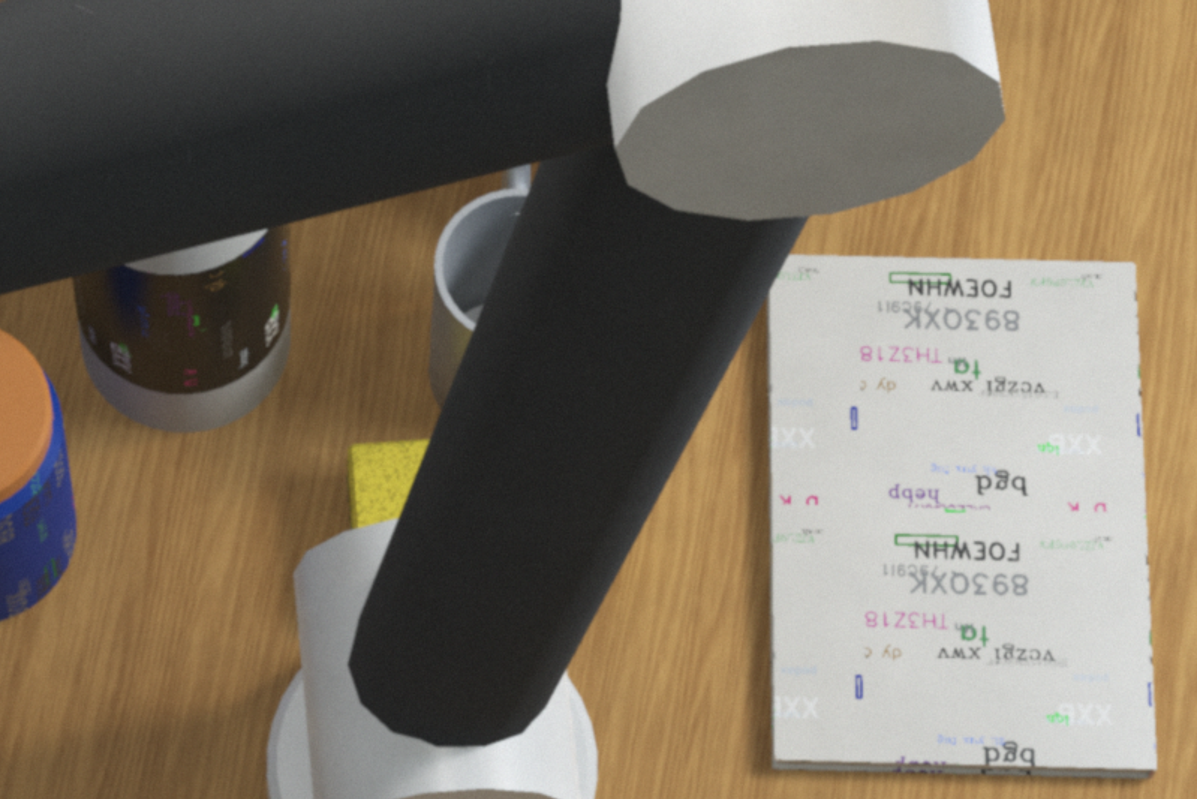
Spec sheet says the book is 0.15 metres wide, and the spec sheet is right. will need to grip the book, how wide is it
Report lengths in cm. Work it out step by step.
Real size = 15.0 cm, as given
Answer: 15.0 cm
